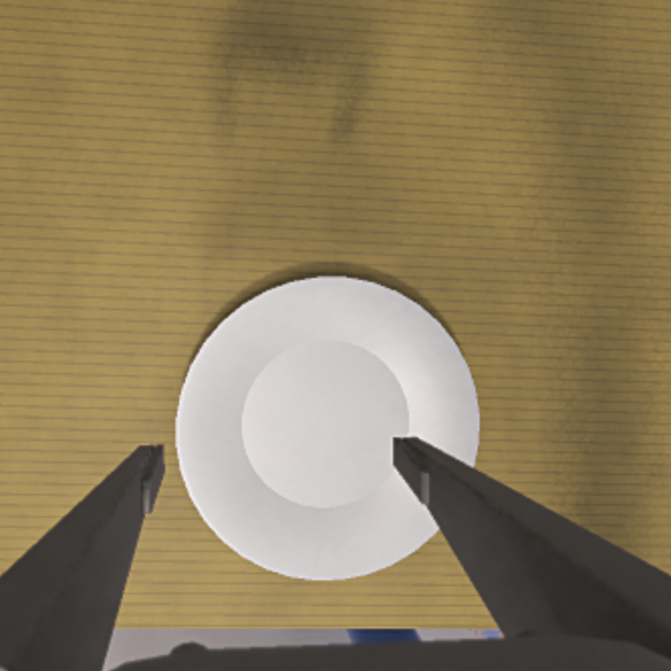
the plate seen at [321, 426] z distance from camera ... 34.5 cm
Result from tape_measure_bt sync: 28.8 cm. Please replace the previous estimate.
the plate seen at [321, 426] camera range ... 28.8 cm
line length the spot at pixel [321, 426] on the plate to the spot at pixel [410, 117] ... 20.7 cm
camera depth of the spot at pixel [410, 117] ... 27.6 cm
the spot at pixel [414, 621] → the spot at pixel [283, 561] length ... 10.5 cm
